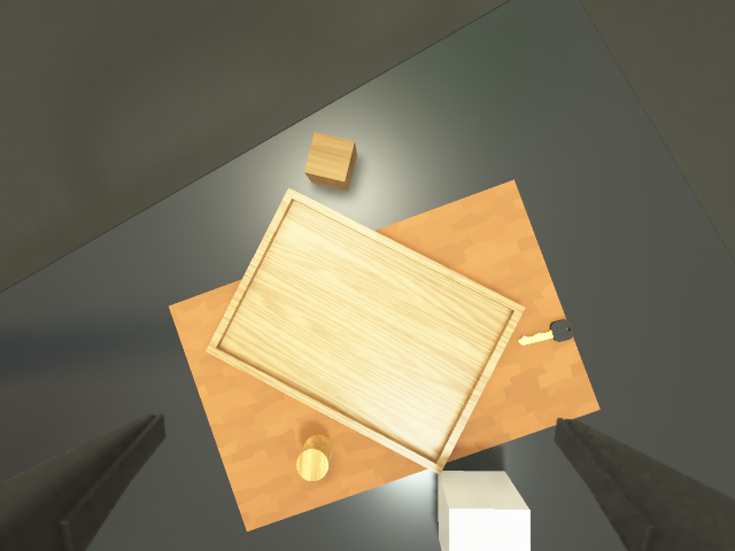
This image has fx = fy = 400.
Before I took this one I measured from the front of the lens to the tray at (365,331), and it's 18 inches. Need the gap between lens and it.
18 inches
